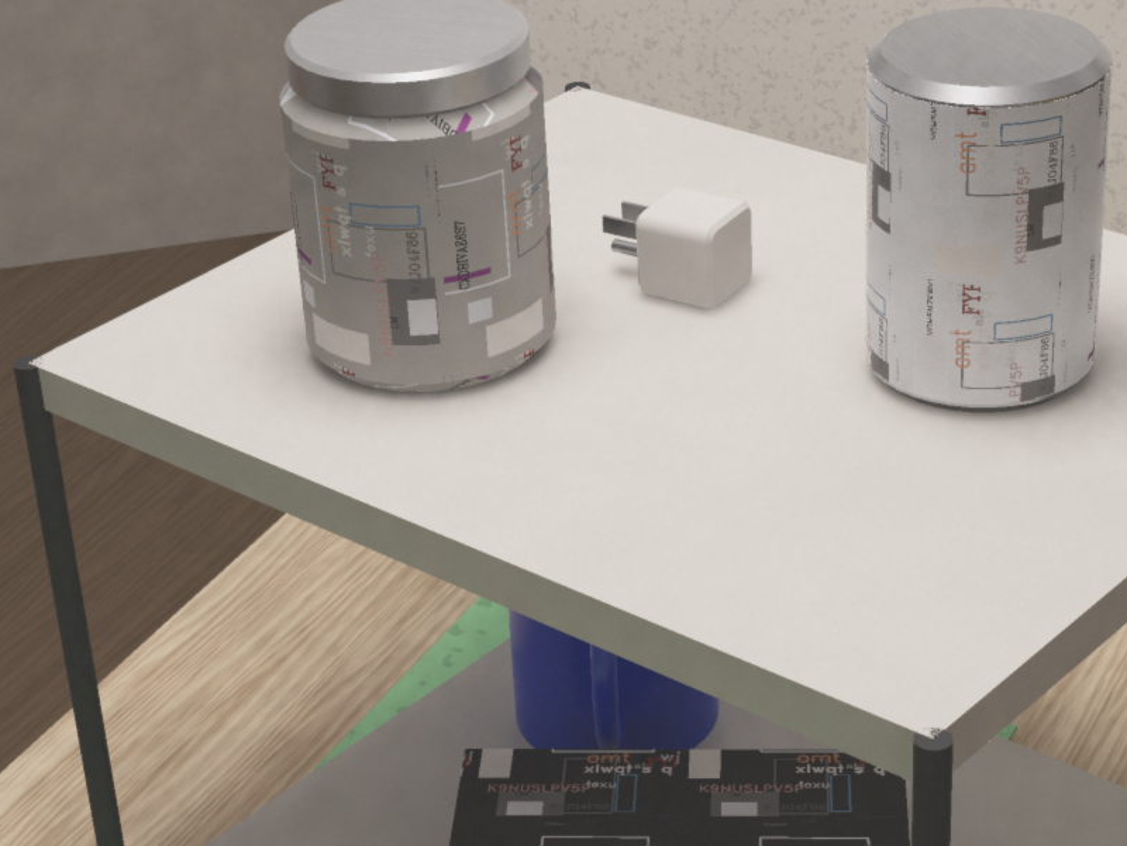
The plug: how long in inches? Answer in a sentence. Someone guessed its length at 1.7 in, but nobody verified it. The span of the plug along its longest direction is 2.1 in.
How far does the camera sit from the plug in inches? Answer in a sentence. The camera sees the plug at a depth of 36.4 in.
